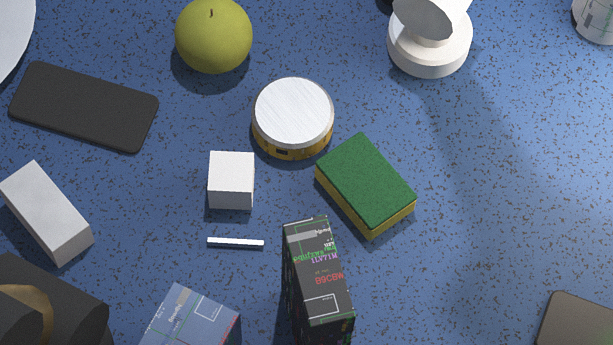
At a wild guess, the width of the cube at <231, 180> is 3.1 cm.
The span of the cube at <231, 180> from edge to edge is 4.4 cm.
